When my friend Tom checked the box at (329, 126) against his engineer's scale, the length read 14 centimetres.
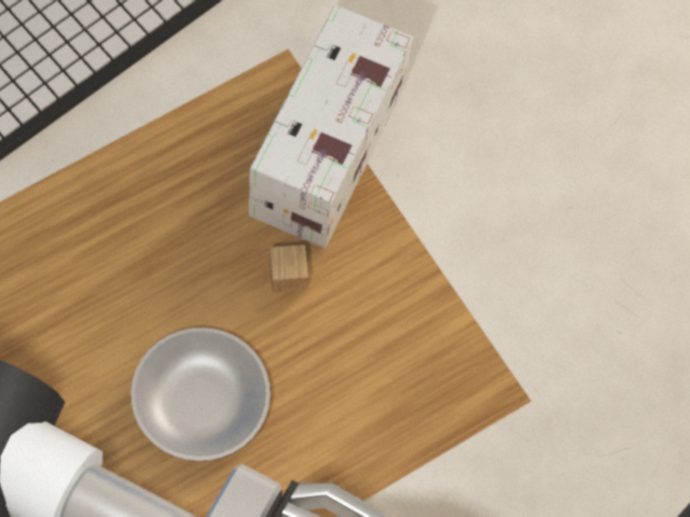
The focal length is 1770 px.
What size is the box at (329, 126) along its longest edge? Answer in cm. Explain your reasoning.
True size = 14.0 cm (given)
No estimate is needed, so the answer is 14.0 cm.
